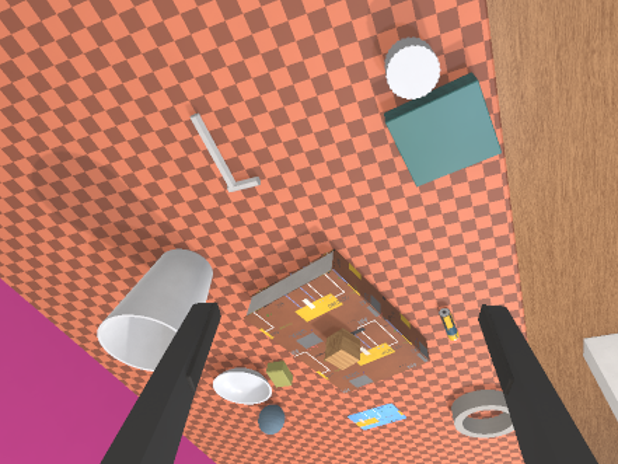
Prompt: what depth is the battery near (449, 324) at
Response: 47.7 centimeters.

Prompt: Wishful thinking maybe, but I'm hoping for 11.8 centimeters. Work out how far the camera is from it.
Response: 47.7 centimeters.

